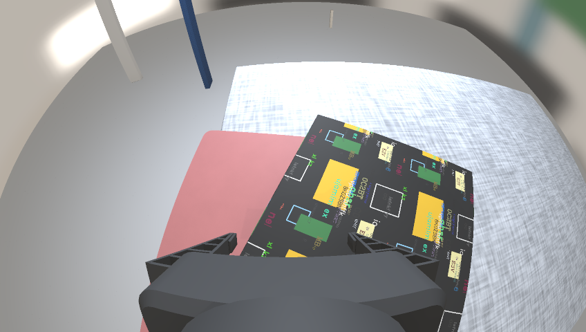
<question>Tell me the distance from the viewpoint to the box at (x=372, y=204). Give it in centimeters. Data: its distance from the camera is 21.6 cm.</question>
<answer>21.6 cm</answer>
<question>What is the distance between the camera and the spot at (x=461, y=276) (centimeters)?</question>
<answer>16.2 cm</answer>
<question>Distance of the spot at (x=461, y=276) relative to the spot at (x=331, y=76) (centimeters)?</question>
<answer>39.6 cm</answer>
